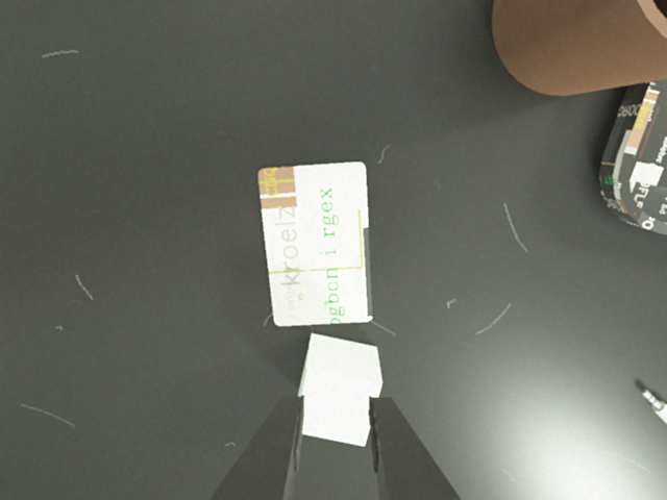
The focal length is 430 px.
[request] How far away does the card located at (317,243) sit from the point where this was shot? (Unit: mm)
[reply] around 226mm
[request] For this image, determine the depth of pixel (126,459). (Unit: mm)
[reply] around 265mm
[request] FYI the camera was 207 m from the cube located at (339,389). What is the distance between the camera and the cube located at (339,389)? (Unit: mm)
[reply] About 207mm, going by the photo. Is 207 m a typo?
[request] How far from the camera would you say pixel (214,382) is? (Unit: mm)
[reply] around 250mm
